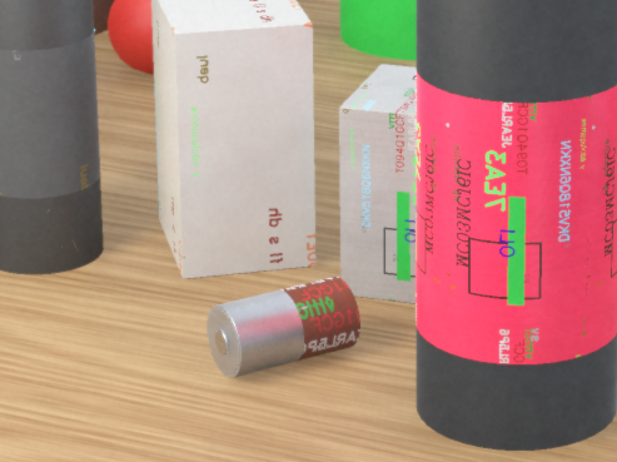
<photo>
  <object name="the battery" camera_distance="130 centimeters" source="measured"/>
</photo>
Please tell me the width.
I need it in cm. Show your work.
Distance from the camera ~ 130.0 cm (as stated)
Edges: (274, 292), (292, 362)
Span in the image = sqrt((292 - 274)**2 + (362 - 292)**2) = 72 px
Focal length ~ 2490 px
Physical span = distance from the camera * span in the image / focal length = 130.0 * 72 / 2490 = 3.8 cm
